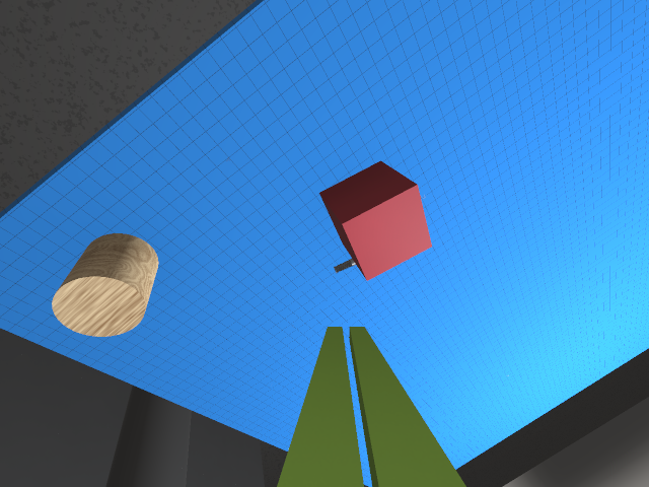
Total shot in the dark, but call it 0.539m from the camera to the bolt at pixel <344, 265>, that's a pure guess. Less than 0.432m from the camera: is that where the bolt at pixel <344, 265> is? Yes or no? Yes
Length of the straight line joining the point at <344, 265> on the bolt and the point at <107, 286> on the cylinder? 0.149m
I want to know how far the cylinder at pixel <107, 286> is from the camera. 0.152m
